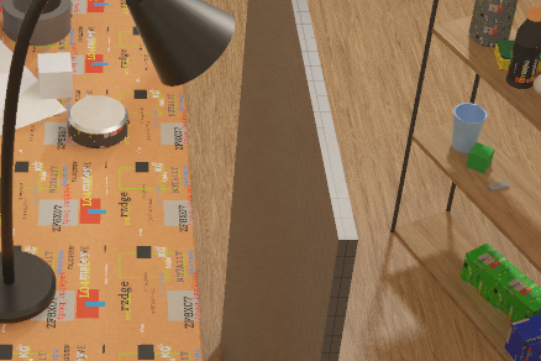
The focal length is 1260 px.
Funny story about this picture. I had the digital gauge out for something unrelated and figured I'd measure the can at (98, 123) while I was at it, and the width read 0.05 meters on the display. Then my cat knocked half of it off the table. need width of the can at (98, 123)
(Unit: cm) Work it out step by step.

Actual span = 5.0 cm, as given
No estimate is needed, so the answer is 5.0 cm.
